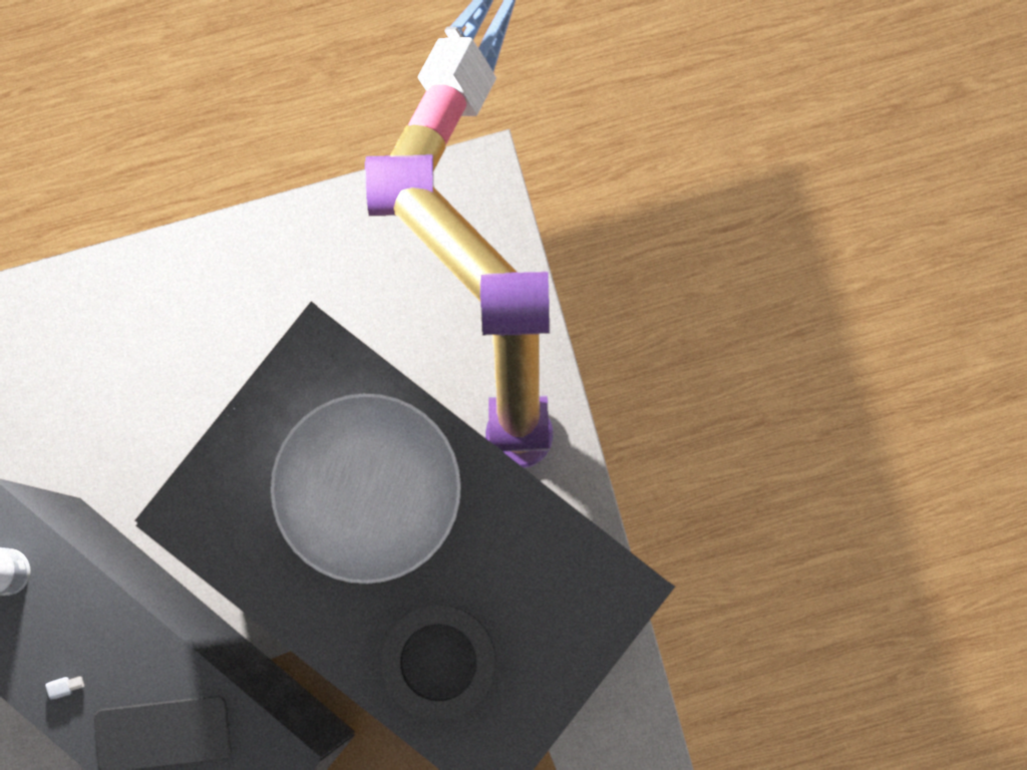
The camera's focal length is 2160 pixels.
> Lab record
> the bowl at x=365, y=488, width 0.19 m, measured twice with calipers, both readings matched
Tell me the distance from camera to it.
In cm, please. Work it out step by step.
Real size ≈ 19.0 cm (given)
Opposite edges: (271, 488), (459, 488)
Size in pixels = 459 - 271 = 188 px
Depth = focal length × real size / size in pixels = 2160 × 19.0 / 188 = 218.3 cm
